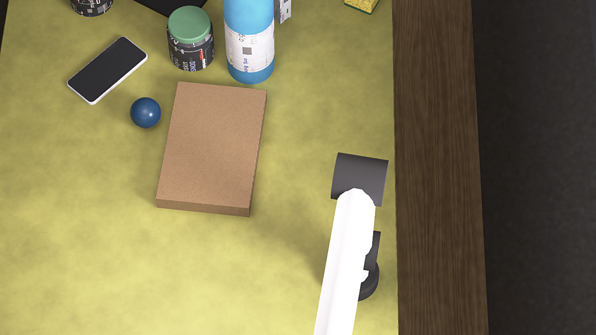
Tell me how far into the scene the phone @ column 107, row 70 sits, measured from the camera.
2.5 meters.

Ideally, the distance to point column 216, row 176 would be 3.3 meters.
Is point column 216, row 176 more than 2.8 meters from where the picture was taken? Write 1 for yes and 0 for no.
0

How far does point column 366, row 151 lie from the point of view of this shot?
2.4 meters.

